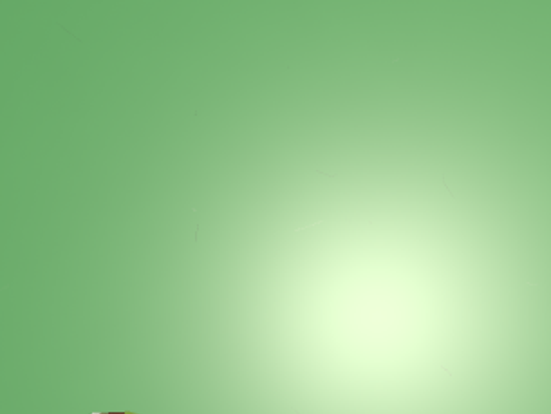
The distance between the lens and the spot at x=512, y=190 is 30.7cm.
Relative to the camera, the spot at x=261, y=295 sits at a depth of 28.8cm.
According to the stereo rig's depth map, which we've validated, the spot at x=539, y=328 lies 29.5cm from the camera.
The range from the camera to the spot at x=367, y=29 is 31.7cm.
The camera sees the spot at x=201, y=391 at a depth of 27.8cm.
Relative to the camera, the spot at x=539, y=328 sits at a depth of 29.5cm.
